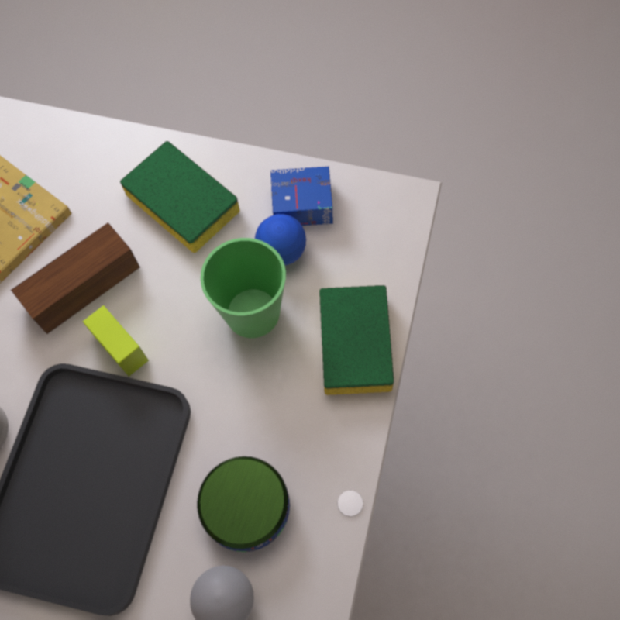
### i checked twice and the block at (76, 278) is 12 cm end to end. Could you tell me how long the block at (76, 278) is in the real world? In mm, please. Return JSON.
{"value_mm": 120}

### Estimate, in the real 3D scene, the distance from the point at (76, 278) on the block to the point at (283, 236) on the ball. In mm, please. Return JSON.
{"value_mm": 216}

